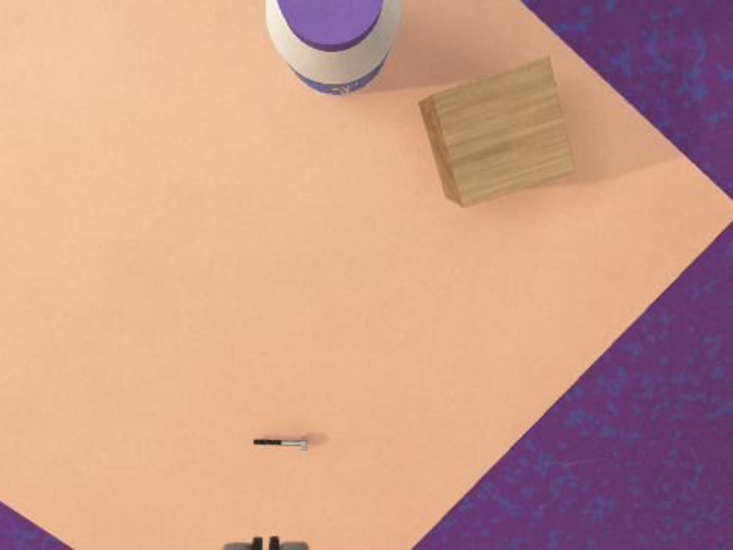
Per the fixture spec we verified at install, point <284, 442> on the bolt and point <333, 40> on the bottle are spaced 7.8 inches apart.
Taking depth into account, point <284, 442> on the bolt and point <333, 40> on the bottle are 7.8 inches apart.
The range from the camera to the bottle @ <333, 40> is 6.2 inches.
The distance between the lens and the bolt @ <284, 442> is 11.2 inches.
